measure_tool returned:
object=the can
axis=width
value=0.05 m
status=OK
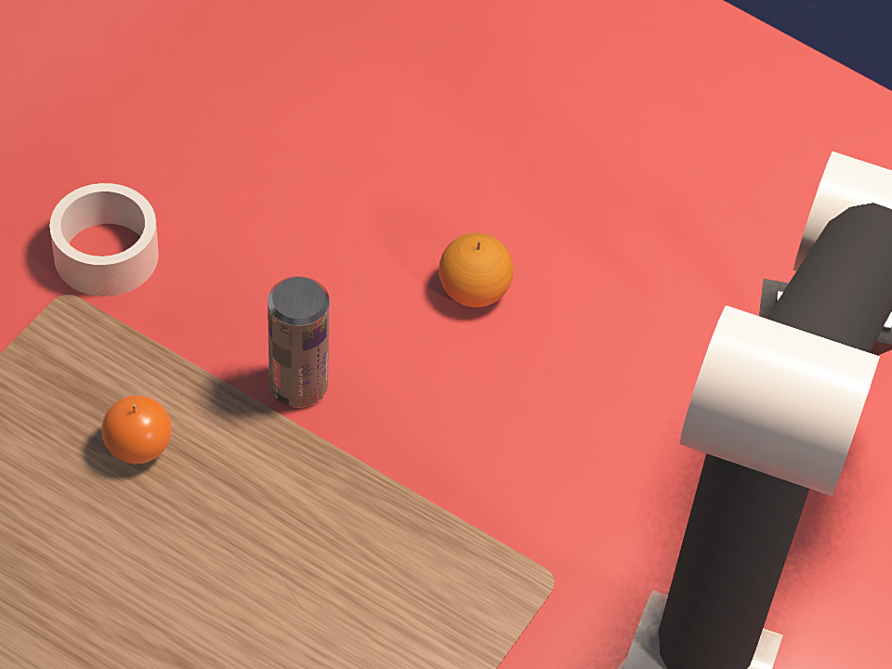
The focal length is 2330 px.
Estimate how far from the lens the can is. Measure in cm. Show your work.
Actual span ≈ 5.0 cm (given)
Endpoints: (268, 341), (328, 341)
Span in pixels = 328 - 268 = 60 px
Distance = focal length * actual span / span in pixels = 2330 * 5.0 / 60 = 194.2 cm
